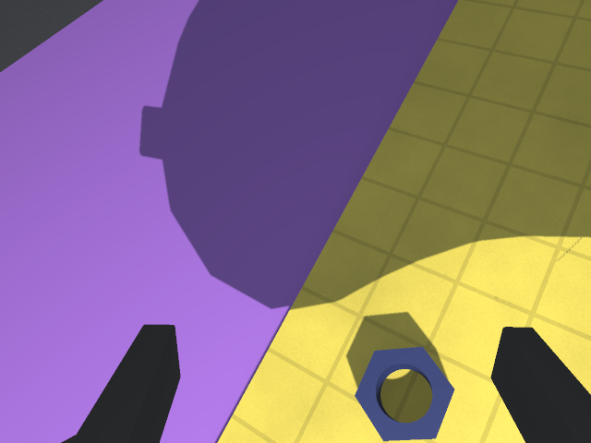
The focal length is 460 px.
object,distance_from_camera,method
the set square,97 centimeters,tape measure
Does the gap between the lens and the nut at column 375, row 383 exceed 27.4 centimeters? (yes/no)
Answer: No
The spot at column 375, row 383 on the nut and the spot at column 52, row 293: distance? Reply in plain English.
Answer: It comes to 18.6 centimeters.
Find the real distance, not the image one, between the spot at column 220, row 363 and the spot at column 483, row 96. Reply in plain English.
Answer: Somewhere around 18.5 centimeters.
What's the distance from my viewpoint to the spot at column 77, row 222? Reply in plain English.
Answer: Close to 27.5 centimeters.
